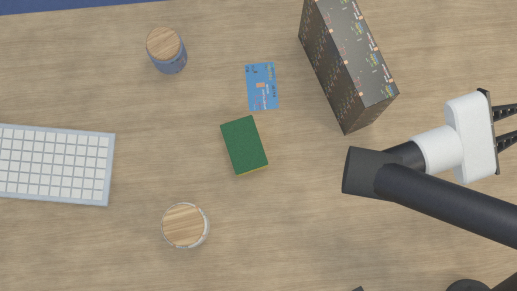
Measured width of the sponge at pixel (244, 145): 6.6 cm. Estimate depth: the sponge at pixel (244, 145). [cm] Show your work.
Actual size = 6.6 cm (as stated)
Opposite edges: (227, 151), (260, 140)
Apparent size = sqrt((260 - 227)^2 + (151 - 140)^2) = 35 px
Focal length: about 790 px
Distance = focal length * actual size / apparent size = 790 * 6.6 / 35 = 149.0 cm
